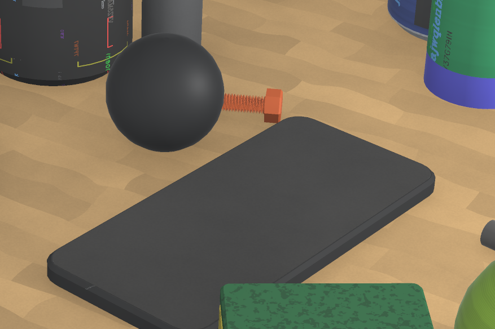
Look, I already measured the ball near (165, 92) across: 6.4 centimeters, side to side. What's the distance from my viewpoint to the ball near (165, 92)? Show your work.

Actual span = 6.4 cm (your figure)
Endpoints: (105, 92), (223, 92)
Span in pixels = 223 - 105 = 118 px
Focal length ≈ 1790 px
Distance = focal length · actual span / span in pixels = 1790 · 6.4 / 118 = 97.1 cm
